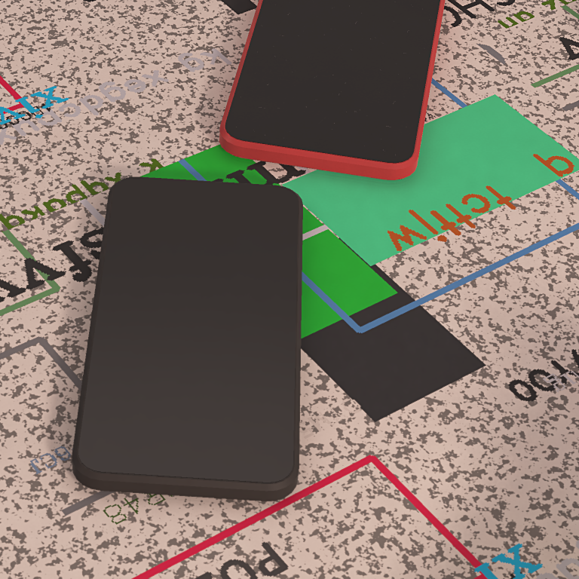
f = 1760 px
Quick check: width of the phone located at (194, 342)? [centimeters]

7.1

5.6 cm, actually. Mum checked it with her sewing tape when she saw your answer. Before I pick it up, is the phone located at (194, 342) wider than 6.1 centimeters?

No.

